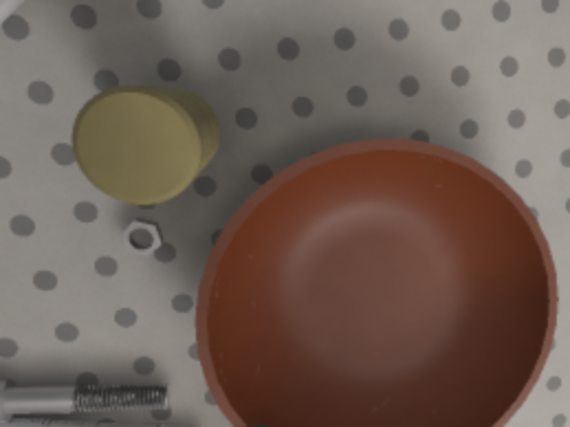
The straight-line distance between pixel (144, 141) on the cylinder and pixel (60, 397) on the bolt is 101 mm.
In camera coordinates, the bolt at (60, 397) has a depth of 202 mm.
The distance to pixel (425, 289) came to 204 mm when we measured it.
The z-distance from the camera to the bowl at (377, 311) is 205 mm.
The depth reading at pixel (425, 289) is 204 mm.
